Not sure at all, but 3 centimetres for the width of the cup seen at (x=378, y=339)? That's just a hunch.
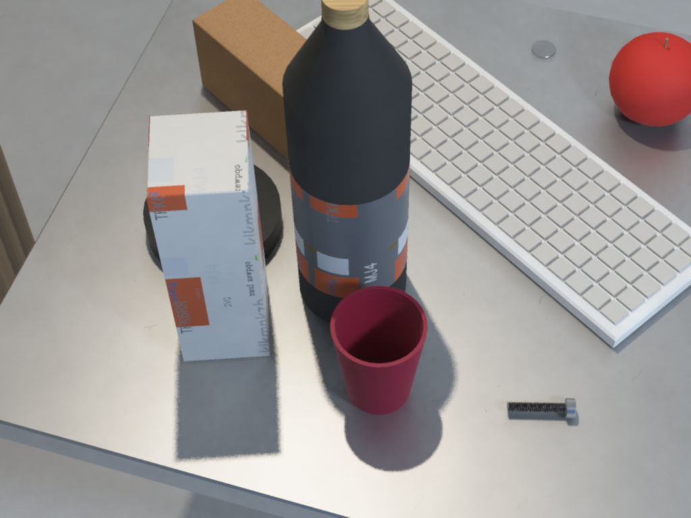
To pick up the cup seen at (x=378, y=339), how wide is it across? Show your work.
Distance from the camera ~ 92.1 cm
Edges: (332, 336), (418, 361)
Size in pixels = sqrt((418 - 332)**2 + (361 - 336)**2) = 90 px
Focal length ~ 1290 px
Real size = distance from the camera * size in pixels / focal length = 92.1 * 90 / 1290 = 6.4 cm
